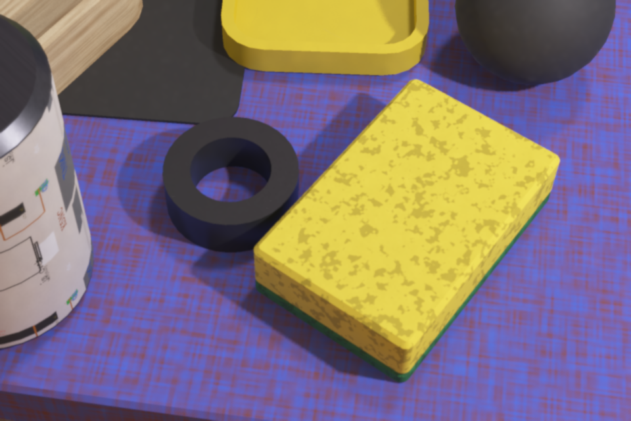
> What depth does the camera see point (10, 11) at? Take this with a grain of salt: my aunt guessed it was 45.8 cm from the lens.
roughly 54.5 cm
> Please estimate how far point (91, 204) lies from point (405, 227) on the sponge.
roughly 13 cm
